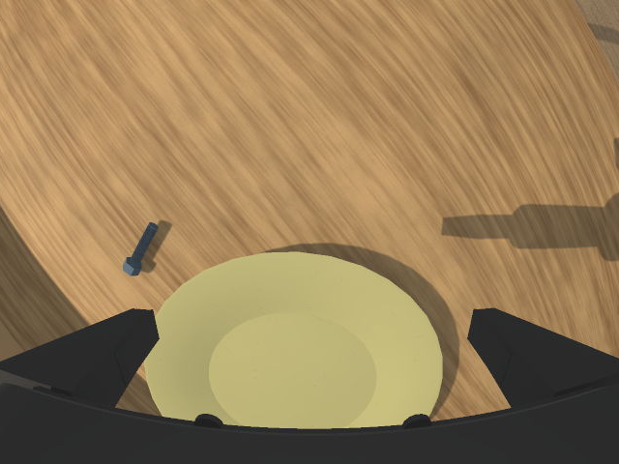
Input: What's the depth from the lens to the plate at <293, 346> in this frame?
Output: Approximately 24.3 cm.
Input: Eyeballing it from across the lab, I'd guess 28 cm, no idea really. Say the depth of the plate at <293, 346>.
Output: Approximately 24.3 cm.
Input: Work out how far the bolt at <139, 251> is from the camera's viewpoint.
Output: Approximately 21.9 cm.
